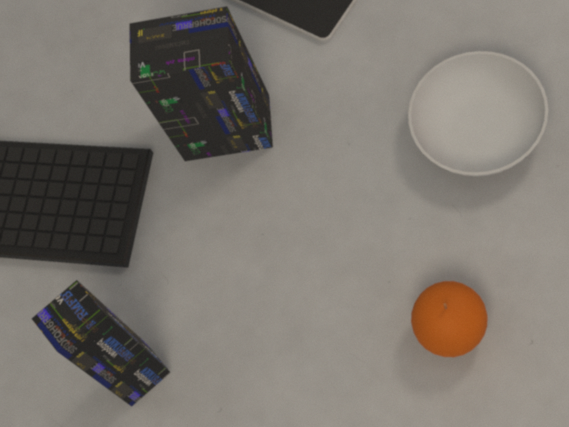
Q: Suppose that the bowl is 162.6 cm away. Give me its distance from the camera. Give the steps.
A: Distance ≈ 162.6 cm (from the question)
So the depth is 162.6 cm.
